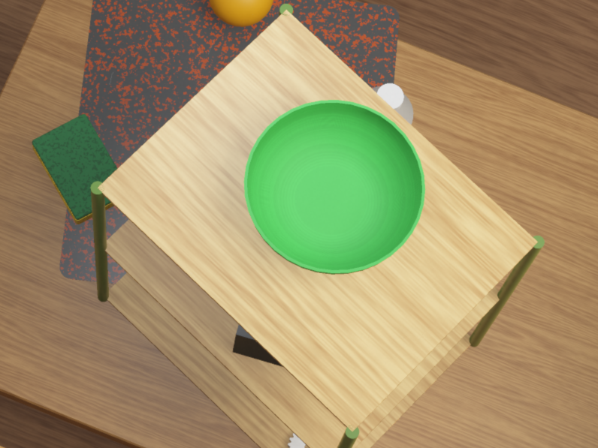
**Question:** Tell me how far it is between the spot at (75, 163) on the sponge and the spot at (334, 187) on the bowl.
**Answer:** 1.6 feet

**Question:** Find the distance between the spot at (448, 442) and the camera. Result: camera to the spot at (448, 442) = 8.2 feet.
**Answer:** 8.2 feet

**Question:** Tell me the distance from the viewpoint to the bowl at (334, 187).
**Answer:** 7 feet

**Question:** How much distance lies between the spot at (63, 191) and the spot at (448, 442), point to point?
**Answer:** 1.7 feet

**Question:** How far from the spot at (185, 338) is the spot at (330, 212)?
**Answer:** 1.4 feet

